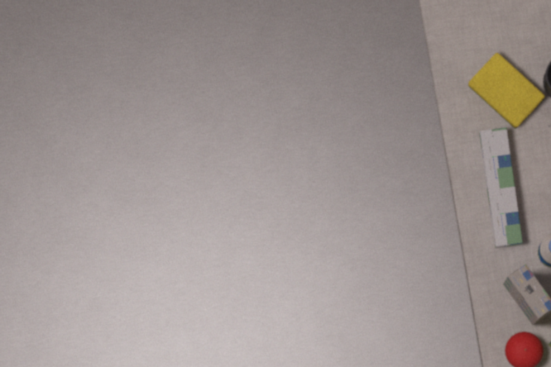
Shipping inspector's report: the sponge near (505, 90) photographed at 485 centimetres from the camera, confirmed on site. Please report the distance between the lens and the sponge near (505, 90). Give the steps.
Depth = 485.0 cm (given)
So the depth is 485.0 cm.
